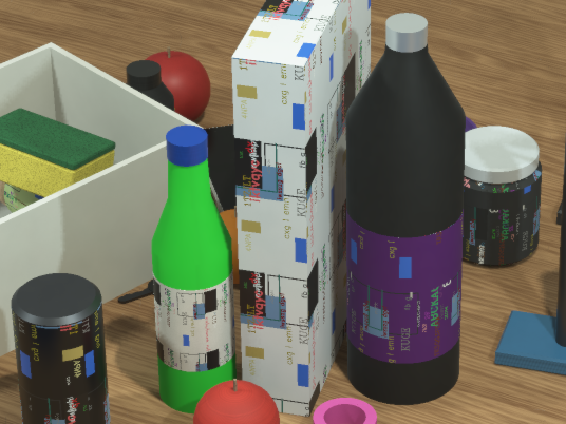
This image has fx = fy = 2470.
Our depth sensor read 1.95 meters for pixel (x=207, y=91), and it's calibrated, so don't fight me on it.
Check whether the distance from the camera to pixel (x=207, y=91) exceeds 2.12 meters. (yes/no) No.
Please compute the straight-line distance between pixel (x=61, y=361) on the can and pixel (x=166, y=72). 0.41 meters.
